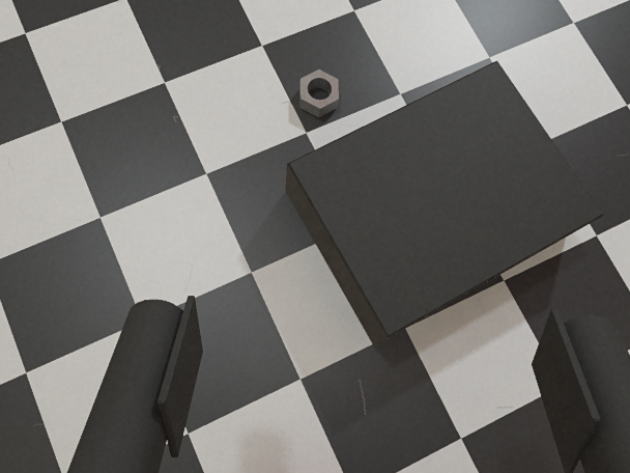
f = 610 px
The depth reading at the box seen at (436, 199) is 22.2 centimetres.
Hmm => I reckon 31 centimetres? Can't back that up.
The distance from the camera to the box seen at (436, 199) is 22.2 centimetres.
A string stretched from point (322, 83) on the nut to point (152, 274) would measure 10.8 centimetres.
